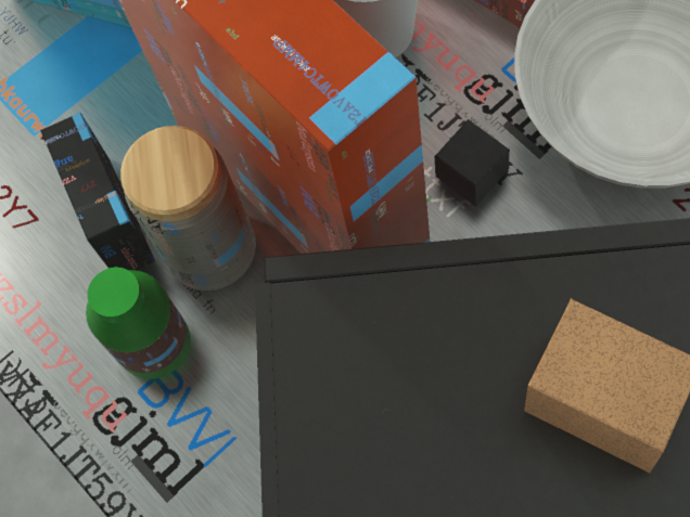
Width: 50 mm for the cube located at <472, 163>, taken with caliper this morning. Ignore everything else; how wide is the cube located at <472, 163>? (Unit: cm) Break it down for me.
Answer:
Real span = 5.0 cm (given)
There's nothing to calculate: the width is 5.0 cm.
